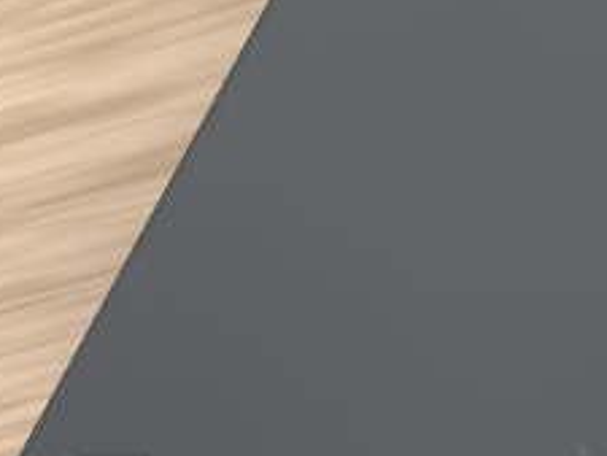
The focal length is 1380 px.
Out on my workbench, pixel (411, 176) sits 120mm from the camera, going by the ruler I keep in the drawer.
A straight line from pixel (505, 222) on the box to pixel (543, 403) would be 19mm long.
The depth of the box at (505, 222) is 121mm.
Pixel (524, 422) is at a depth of 129mm.
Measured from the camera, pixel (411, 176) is 120mm away.
